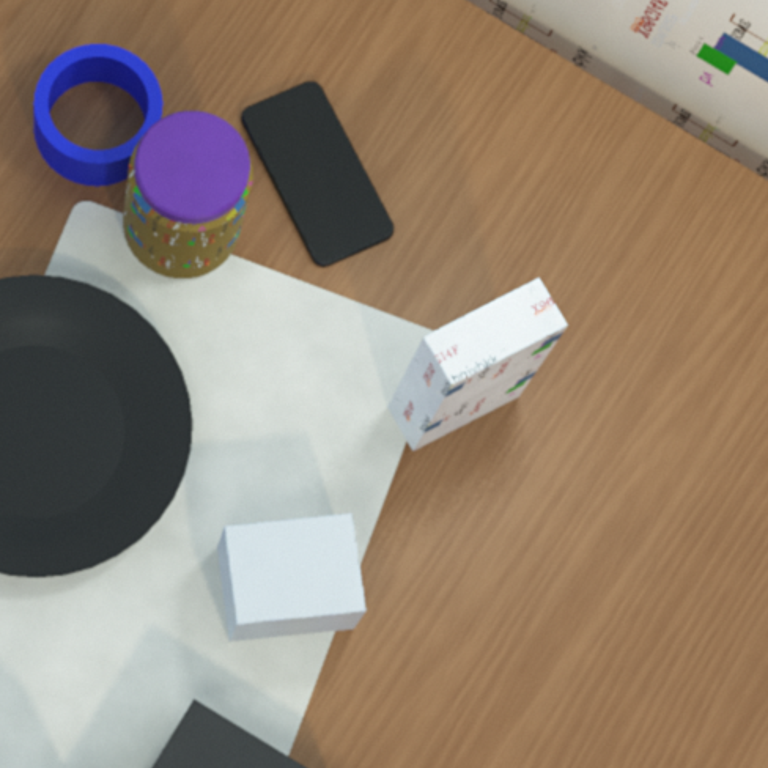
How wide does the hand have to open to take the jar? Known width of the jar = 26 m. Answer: 26 m can't be right. It looks like about 0.09 m.
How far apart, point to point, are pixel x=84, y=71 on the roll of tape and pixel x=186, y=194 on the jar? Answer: 0.19 m
